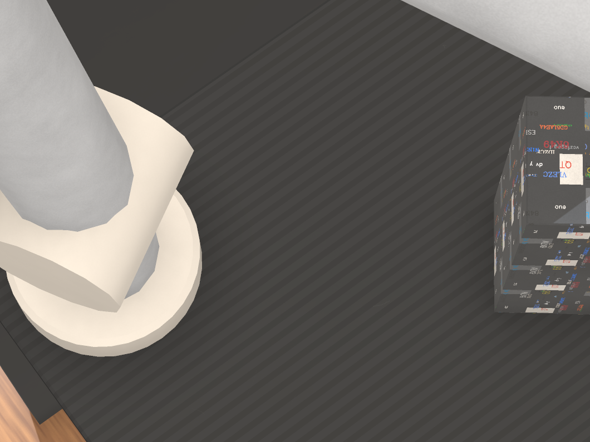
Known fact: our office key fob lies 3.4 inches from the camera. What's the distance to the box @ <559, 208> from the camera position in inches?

~43.1 inches

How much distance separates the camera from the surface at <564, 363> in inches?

~50 inches

